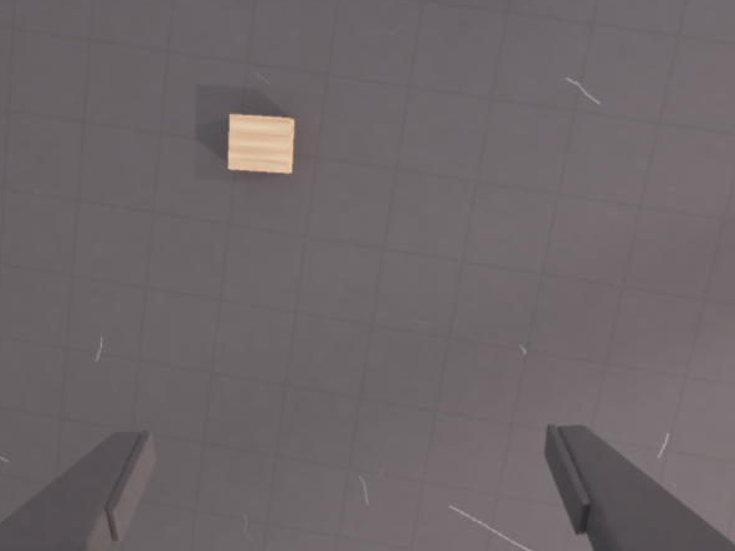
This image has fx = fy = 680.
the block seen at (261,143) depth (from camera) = 372 mm
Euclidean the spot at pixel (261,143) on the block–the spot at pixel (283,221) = 47 mm
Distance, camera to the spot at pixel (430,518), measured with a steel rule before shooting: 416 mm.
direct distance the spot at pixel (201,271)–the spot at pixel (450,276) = 145 mm
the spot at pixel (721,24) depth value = 362 mm
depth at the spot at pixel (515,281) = 390 mm
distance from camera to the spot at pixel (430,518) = 416 mm
